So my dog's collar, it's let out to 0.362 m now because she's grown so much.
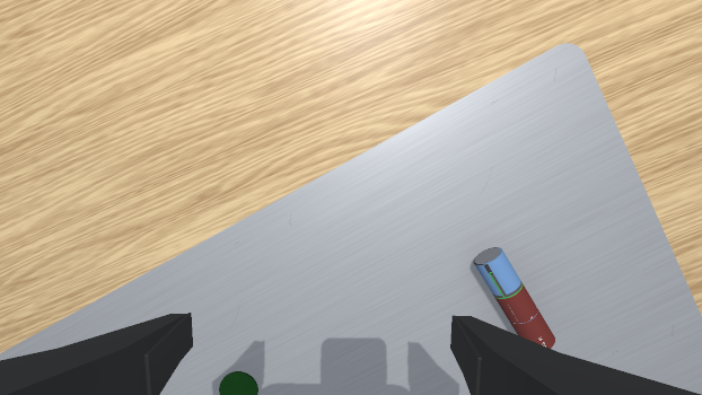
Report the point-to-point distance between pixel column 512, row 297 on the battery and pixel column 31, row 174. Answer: 0.301 m.
